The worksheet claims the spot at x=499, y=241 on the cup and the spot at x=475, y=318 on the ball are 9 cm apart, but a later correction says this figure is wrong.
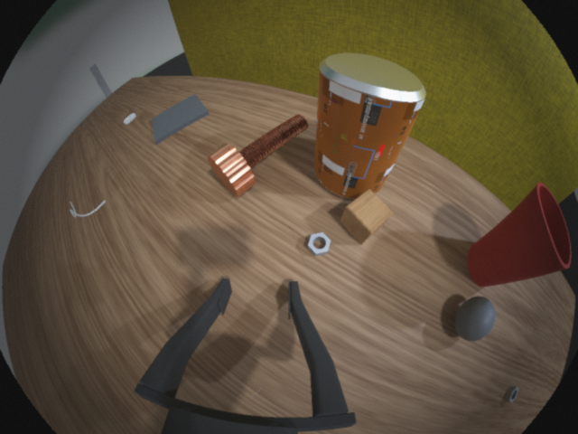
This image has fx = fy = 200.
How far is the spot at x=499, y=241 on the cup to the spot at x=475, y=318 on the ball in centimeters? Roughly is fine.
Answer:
7
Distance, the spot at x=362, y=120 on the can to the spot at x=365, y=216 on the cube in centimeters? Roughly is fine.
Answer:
7
